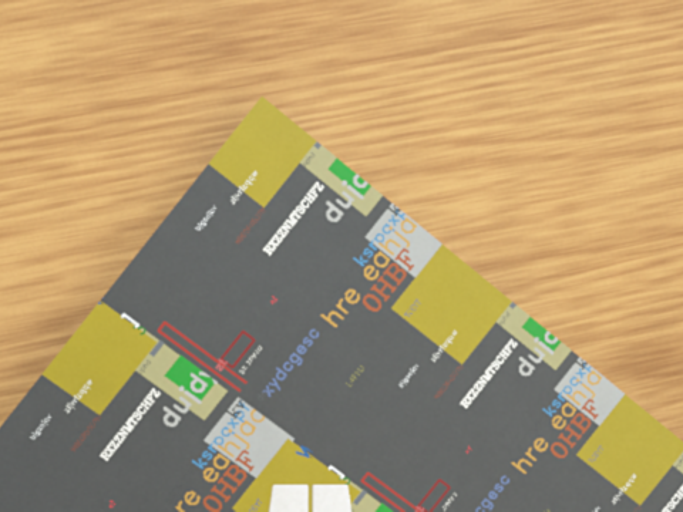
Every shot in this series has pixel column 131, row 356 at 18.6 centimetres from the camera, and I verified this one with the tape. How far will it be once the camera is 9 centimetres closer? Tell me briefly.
That comes to 9.6 centimetres.
